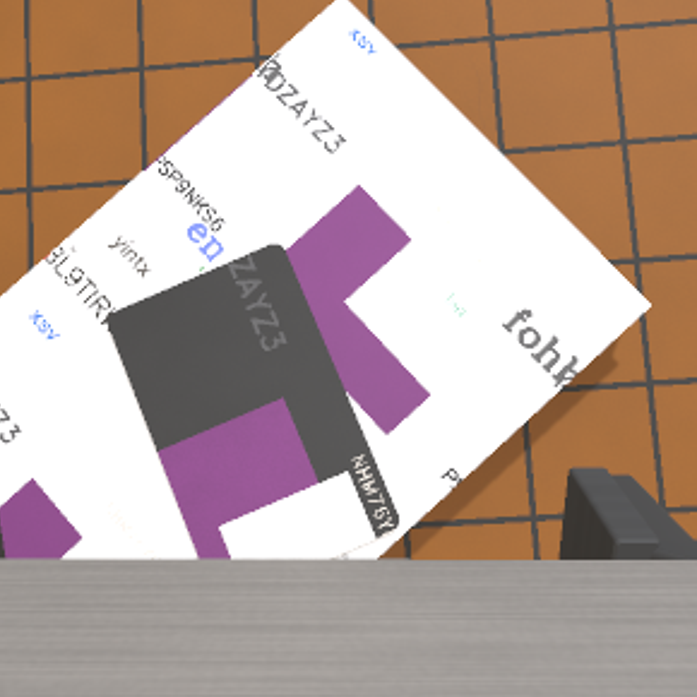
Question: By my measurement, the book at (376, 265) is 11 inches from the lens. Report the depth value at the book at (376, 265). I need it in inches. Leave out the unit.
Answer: 11

